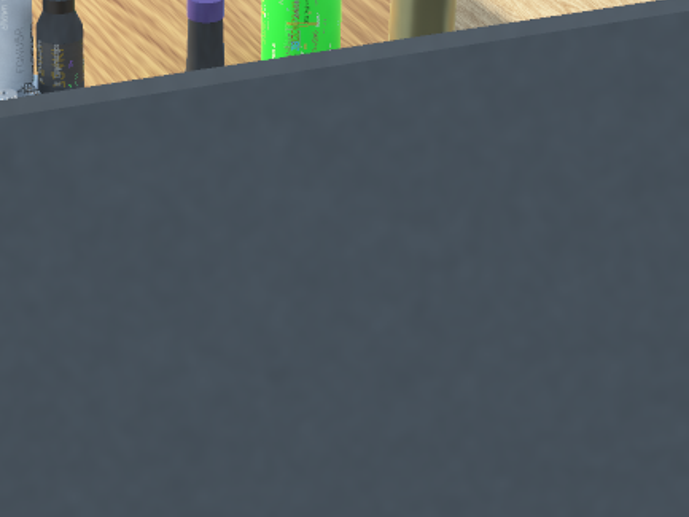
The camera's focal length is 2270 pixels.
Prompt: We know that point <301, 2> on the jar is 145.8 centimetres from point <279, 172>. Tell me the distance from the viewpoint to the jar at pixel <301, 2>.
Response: ~291.2 centimetres.

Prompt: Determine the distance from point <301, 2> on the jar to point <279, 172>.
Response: 145.8 centimetres.

